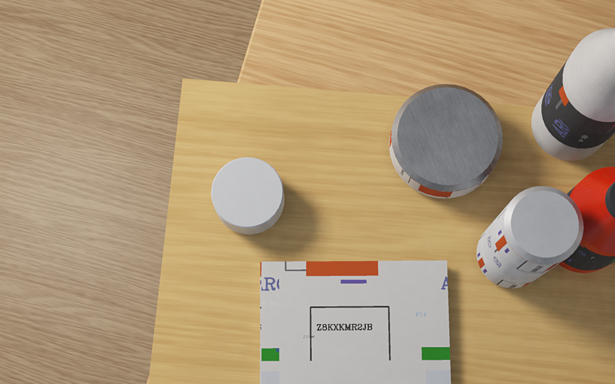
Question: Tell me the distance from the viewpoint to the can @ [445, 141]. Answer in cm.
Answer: The can @ [445, 141] sits about 86.7 centimetres away.

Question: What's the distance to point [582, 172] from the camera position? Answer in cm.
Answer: It's 89.8 centimetres away.

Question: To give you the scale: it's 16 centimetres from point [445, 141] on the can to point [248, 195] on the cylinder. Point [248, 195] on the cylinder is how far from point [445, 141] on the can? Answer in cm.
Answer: From what you told me, 16 centimetres.

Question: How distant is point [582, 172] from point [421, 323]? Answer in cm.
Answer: It comes to 18.2 centimetres.

